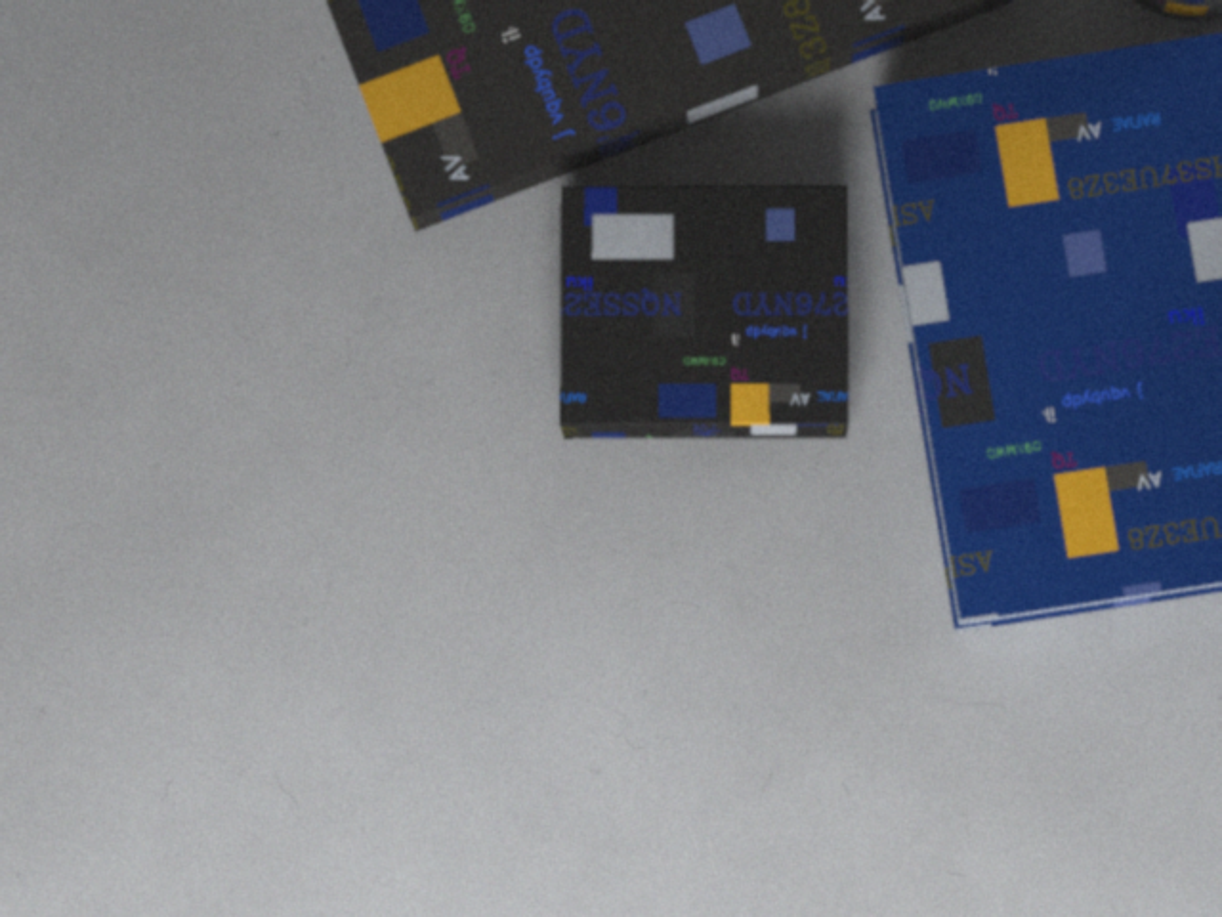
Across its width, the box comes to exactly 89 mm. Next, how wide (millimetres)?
The physical width of the box comes out to 89 mm.

